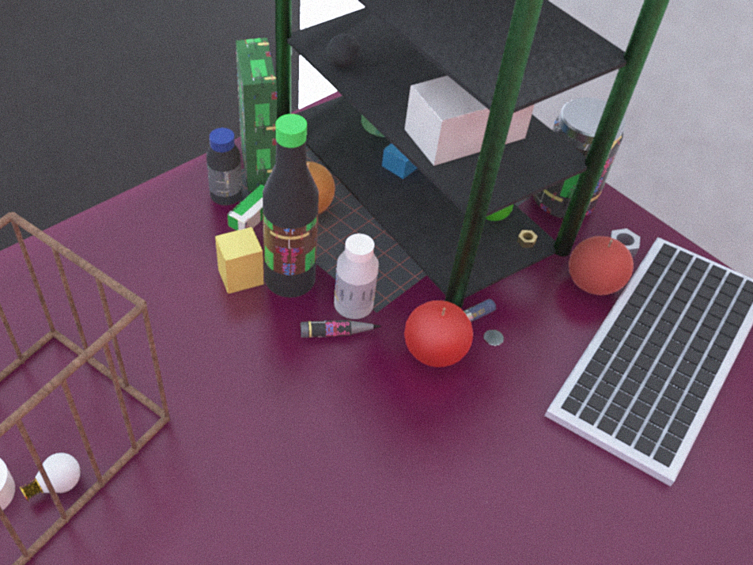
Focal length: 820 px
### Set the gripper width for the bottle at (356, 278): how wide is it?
Approximately 4 centimeters.

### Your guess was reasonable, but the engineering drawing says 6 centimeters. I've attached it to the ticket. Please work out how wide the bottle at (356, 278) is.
No need to estimate: it's 6 centimeters.

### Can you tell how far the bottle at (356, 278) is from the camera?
It's 120 centimeters away.

